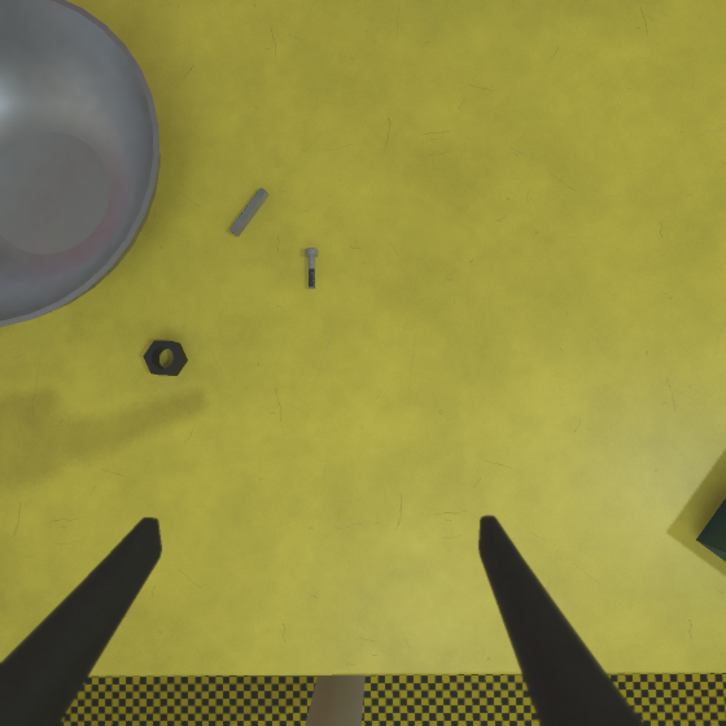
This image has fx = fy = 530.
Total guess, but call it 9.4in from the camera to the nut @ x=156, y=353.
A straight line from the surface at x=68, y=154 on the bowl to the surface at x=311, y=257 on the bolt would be 6.3in long.
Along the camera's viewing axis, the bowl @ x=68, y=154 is 12.4in out.
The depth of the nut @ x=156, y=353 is 11.9in.
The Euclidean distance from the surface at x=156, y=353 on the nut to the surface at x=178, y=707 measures 41.6in.
